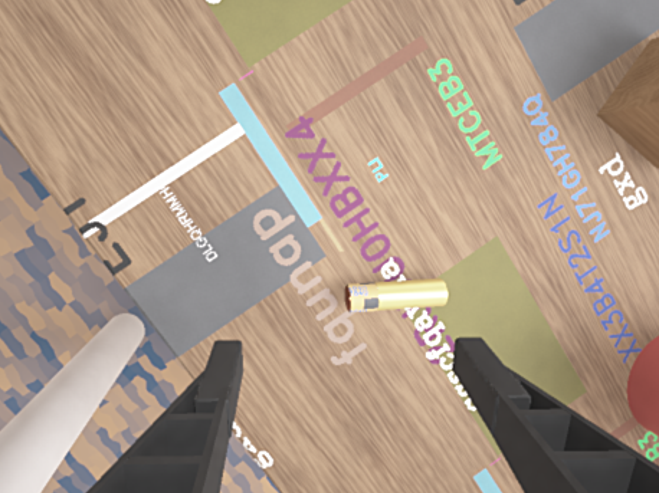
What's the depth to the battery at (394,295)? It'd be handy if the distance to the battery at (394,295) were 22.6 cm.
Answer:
20.8 cm
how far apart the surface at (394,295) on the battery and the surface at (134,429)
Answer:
106.5 cm
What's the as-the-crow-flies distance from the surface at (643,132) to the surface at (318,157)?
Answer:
16.8 cm
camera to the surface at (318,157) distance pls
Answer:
20.4 cm
